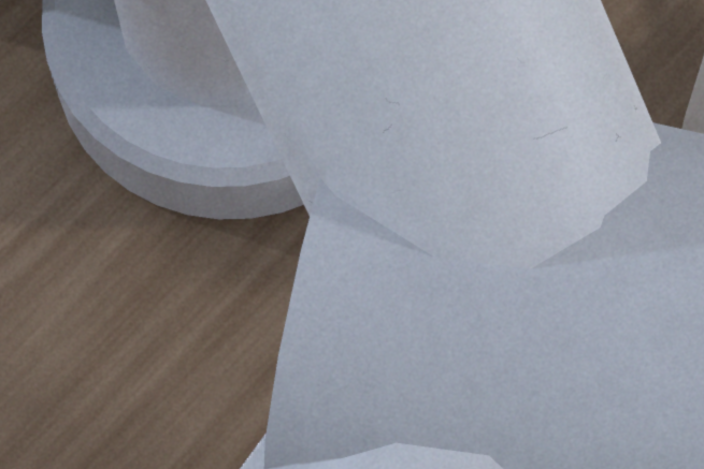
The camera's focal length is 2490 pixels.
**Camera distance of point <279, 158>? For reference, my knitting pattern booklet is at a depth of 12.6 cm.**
about 67.6 cm

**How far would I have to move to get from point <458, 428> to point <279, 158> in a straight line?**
about 27.1 cm

